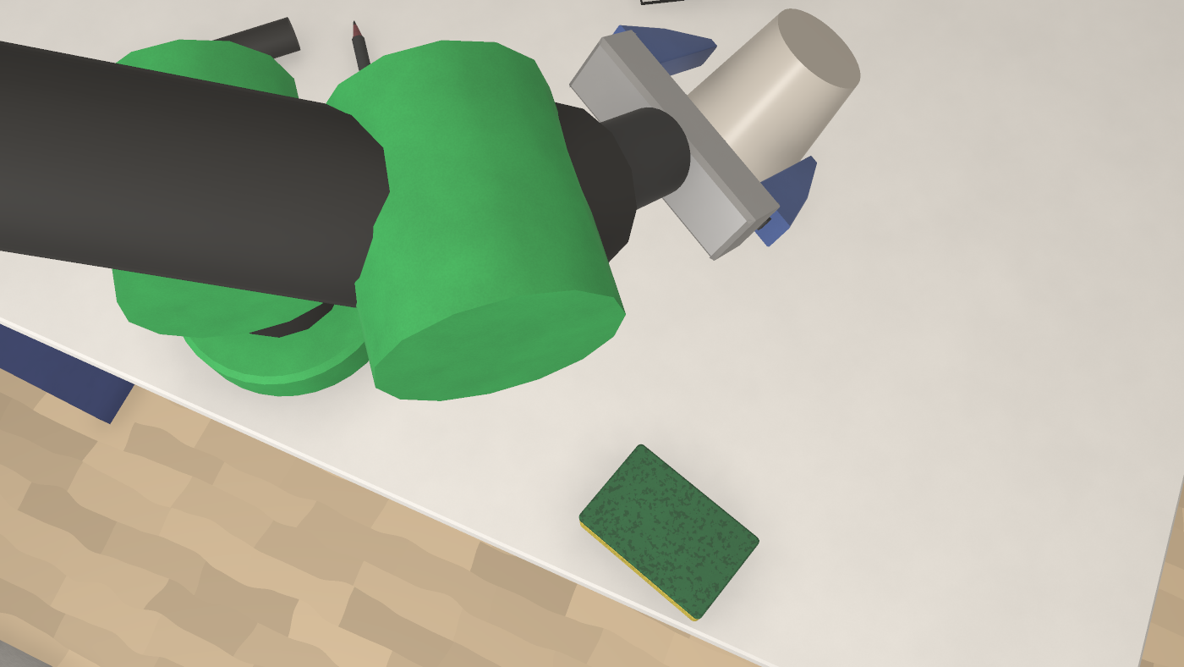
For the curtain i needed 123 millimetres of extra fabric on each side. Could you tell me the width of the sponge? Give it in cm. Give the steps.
Distance: about 57.6 cm
Endpoints: (635, 572), (700, 491)
Size in pixels = sqrt((700 - 635)^2 + (572 - 491)^2) = 104 px
Focal length: about 970 px
Real size = distance * size in pixels / focal length = 57.6 * 104 / 970 = 6.2 cm
